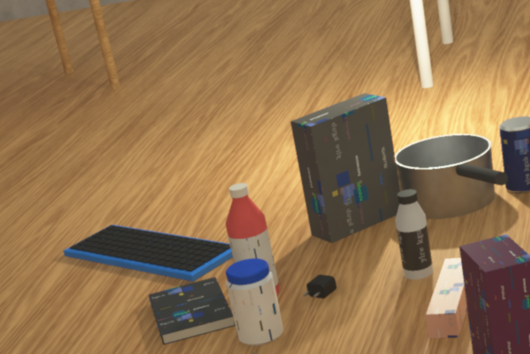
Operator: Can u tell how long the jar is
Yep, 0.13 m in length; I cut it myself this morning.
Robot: The overall length of the jar works out to 0.13 m.
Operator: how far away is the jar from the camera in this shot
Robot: The jar is at a depth of 1.78 m.
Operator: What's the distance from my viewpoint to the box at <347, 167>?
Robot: The camera is separated from the box at <347, 167> by 2.08 m.
